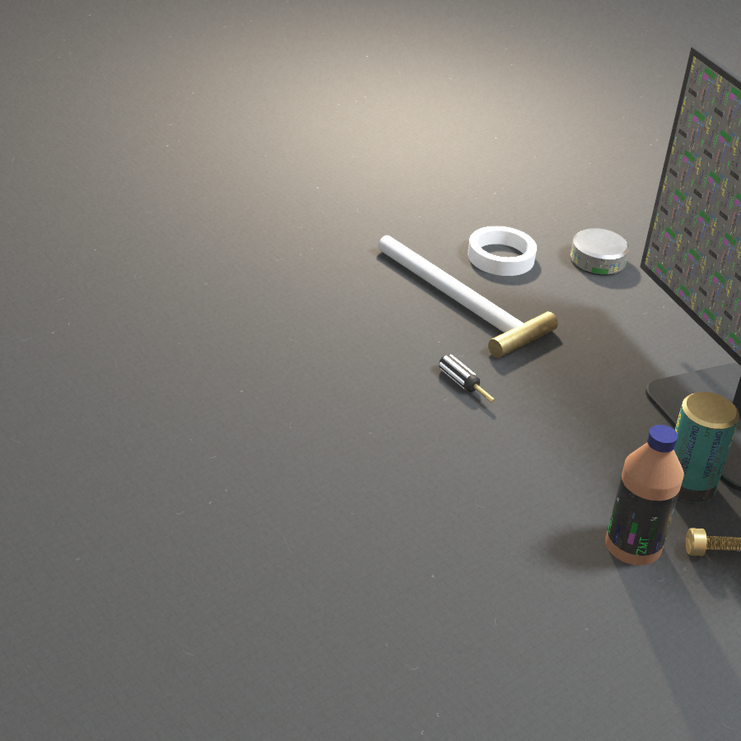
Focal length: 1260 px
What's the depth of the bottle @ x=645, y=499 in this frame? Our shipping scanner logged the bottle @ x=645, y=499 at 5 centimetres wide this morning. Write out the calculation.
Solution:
Actual span = 5.0 cm, as given
Opposite edges: (618, 487), (676, 502)
Apparent span = sqrt((676 - 618)^2 + (502 - 487)^2) = 60 px
Distance = focal length * actual span / apparent span = 1260 * 5.0 / 60 = 105.0 cm
